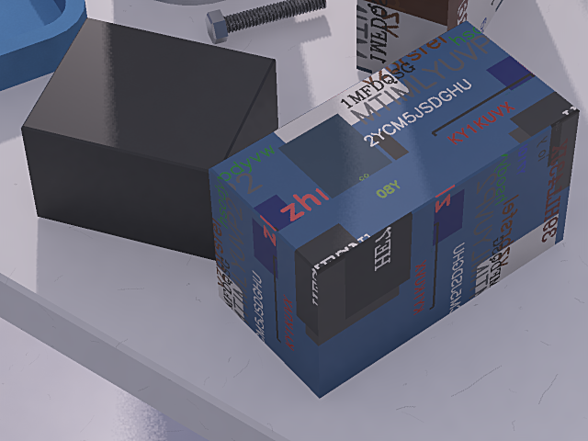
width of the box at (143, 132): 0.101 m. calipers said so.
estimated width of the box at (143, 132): 0.101 m.
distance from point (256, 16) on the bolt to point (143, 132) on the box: 0.158 m.
